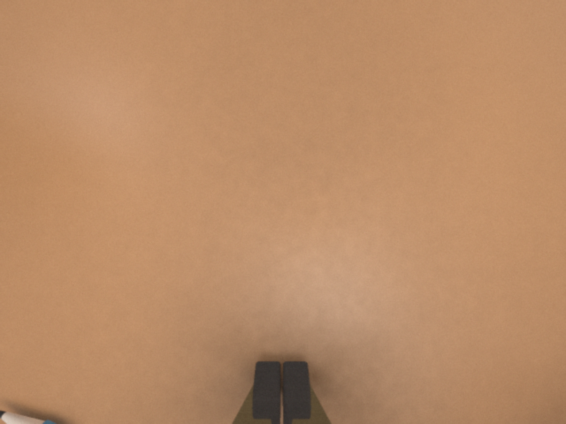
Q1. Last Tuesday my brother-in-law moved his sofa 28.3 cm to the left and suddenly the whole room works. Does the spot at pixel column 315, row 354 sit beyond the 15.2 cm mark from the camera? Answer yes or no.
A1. No.

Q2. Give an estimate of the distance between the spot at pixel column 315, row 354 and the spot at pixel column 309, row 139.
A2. Around 7.8 cm.

